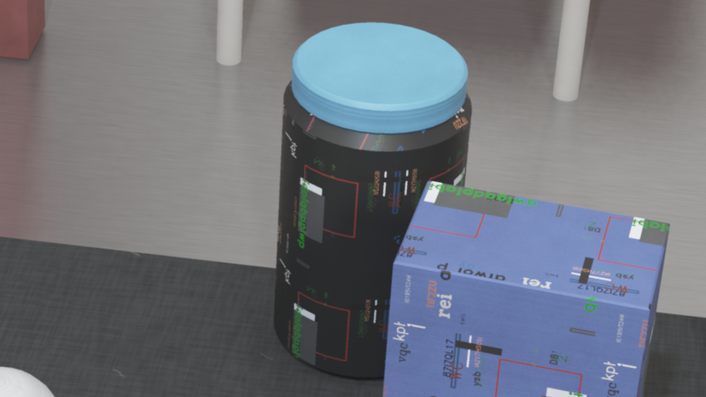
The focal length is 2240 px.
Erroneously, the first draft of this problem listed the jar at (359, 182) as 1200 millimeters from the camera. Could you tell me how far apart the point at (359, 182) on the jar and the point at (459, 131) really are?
Around 49 millimeters
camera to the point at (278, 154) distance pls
Around 2357 millimeters
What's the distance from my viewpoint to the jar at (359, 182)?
Around 957 millimeters
